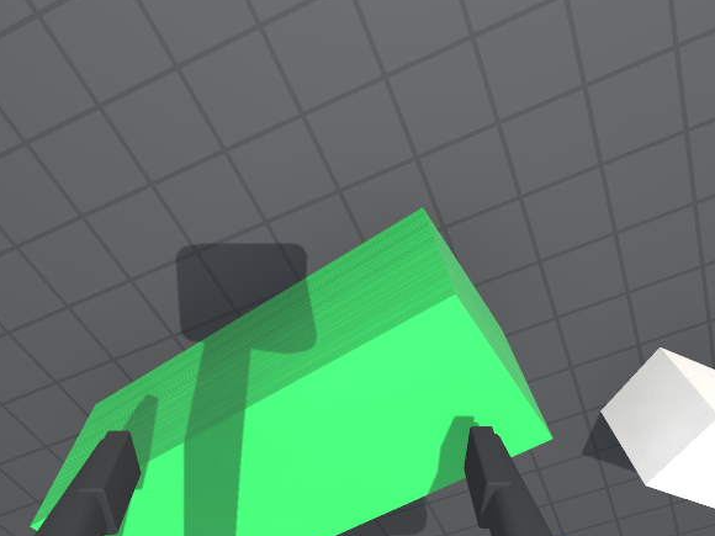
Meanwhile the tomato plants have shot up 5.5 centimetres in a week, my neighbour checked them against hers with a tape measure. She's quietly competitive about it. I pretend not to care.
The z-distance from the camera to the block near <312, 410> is 14.6 centimetres.
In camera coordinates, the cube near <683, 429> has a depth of 18.8 centimetres.
